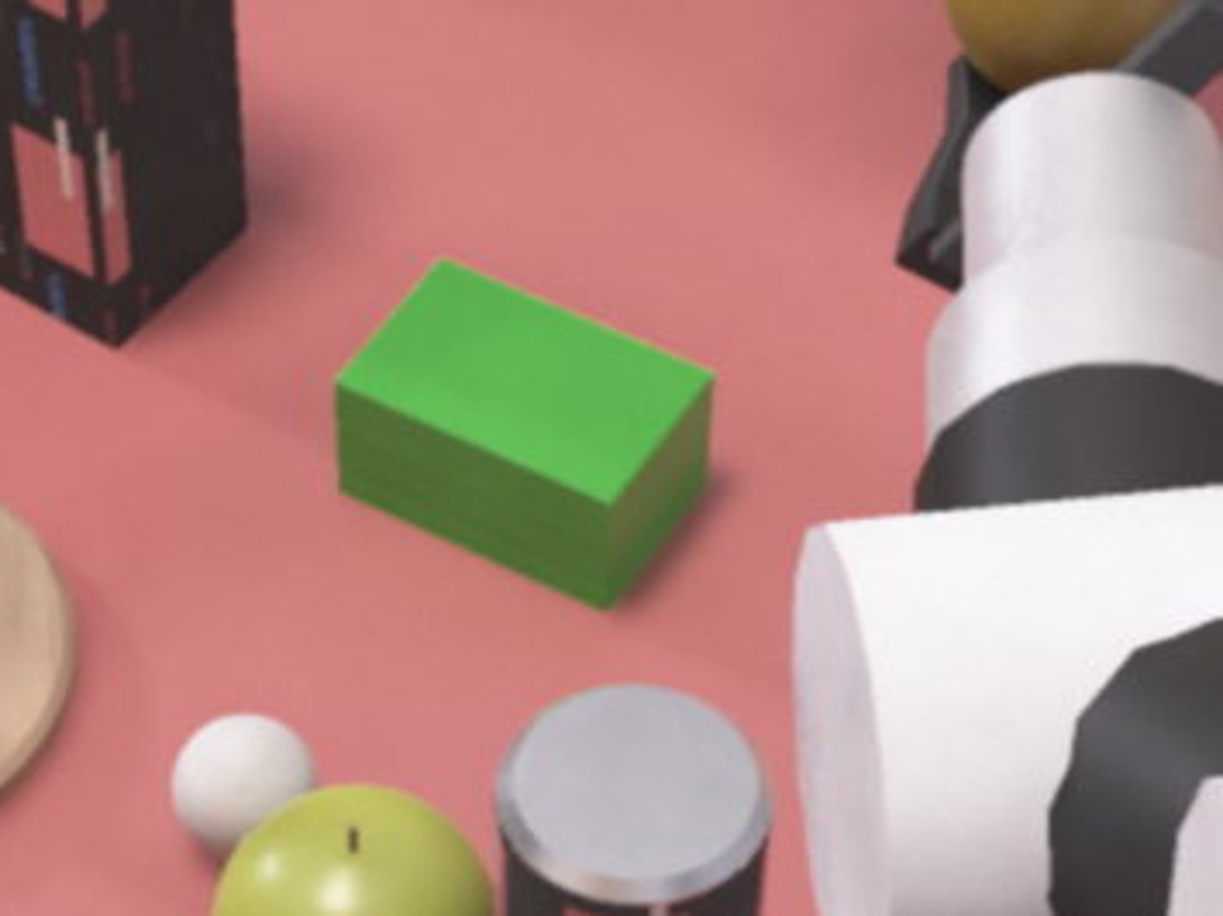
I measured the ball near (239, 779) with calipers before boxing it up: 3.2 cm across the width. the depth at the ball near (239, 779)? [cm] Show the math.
Real size ≈ 3.2 cm, as given
Endpoints: (179, 822), (294, 734)
Size in pixels = √((294 - 179)² + (822 - 734)²) = 145 px
Focal length ≈ 3960 px
Depth = focal length × real size / size in pixels = 3960 × 3.2 / 145 = 87.4 cm
